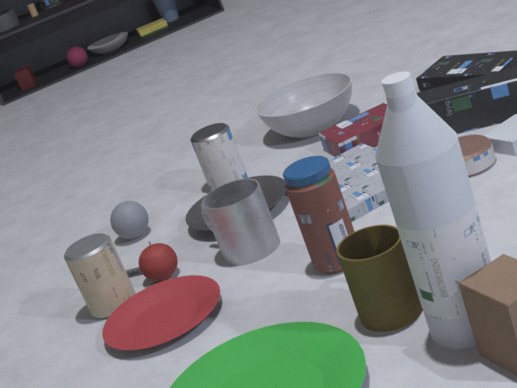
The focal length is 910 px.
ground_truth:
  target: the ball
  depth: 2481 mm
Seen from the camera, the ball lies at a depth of 2481 mm.
